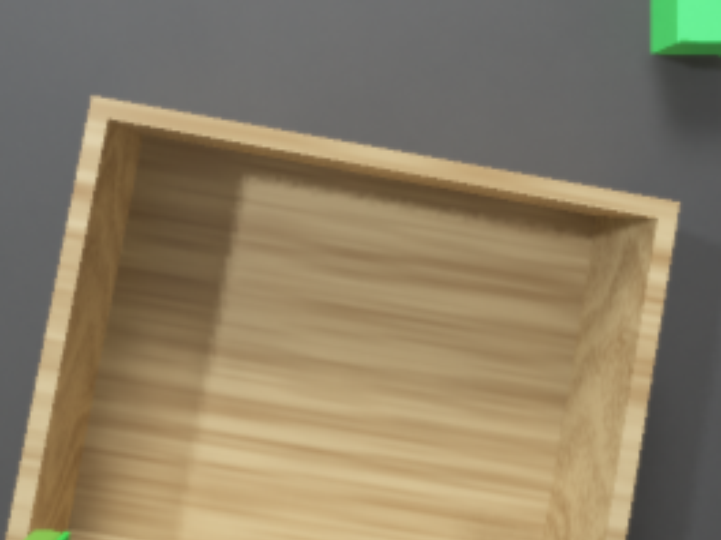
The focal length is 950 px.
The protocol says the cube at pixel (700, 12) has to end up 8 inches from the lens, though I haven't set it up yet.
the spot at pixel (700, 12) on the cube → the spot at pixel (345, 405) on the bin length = 6 inches.
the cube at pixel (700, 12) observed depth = 11 inches.
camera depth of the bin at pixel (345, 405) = 12 inches.
